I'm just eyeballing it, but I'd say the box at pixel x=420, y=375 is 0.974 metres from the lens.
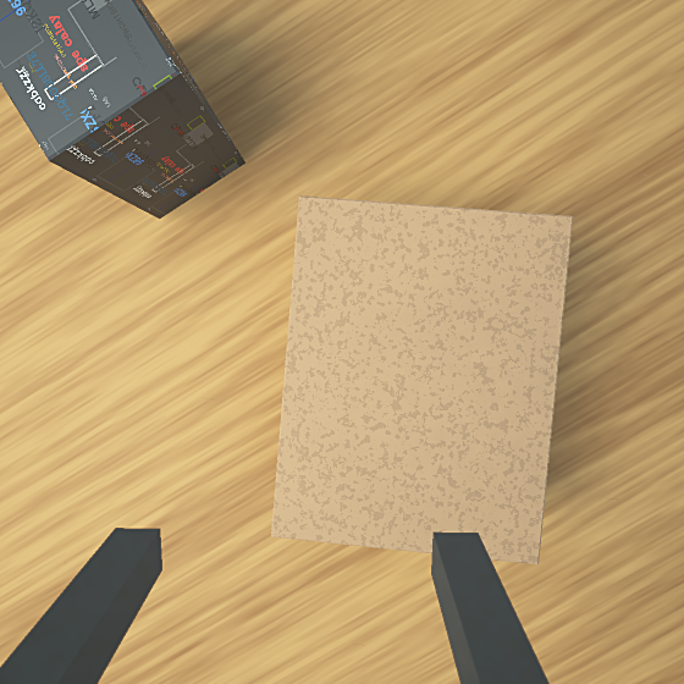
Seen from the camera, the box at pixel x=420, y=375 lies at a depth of 0.206 metres.
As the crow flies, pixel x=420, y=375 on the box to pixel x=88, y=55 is 0.164 metres.
